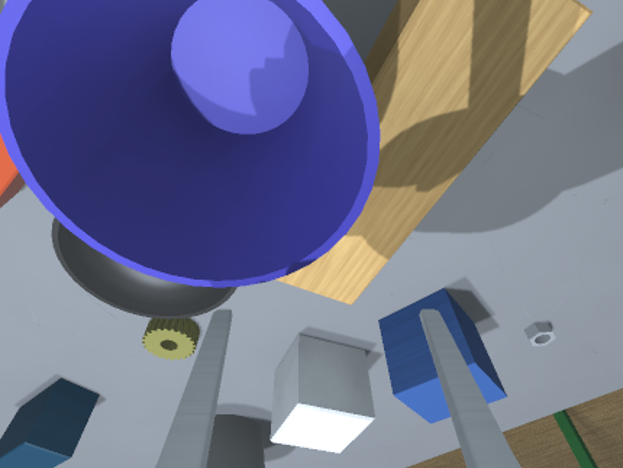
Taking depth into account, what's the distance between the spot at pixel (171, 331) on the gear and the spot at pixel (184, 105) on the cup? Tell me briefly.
Around 0.152 metres, point to point.
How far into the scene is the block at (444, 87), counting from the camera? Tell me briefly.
0.138 metres.
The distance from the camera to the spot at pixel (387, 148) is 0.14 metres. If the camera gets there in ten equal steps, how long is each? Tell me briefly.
That comes to 0.014 metres.
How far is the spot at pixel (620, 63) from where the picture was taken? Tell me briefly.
Depth: 0.149 metres.
